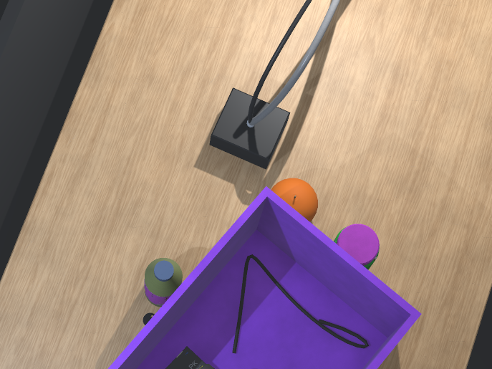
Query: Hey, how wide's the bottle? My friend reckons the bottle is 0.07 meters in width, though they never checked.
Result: 0.06 meters.
